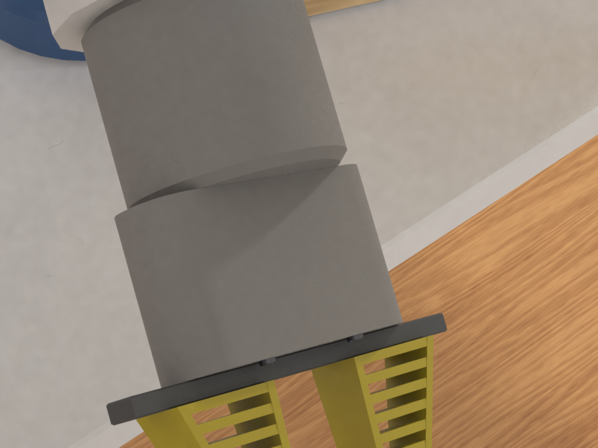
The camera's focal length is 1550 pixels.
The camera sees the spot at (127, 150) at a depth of 0.431 m.
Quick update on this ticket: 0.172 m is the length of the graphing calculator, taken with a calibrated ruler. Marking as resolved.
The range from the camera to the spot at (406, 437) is 0.466 m.
